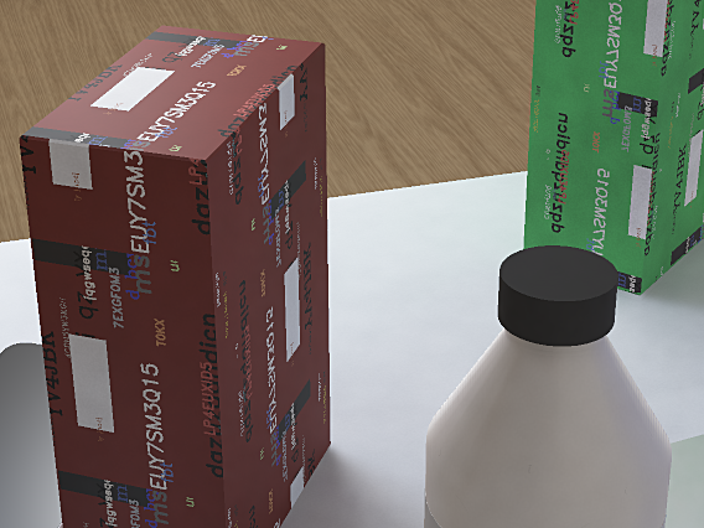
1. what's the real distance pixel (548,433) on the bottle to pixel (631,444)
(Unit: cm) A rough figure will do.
~2 cm
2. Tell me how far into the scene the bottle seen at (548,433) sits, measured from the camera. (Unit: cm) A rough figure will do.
41 cm from the camera.
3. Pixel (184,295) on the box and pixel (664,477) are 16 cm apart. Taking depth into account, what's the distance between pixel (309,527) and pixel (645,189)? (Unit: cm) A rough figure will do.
It comes to 23 cm.
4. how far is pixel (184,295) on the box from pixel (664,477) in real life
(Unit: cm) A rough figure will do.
16 cm, as you mentioned.
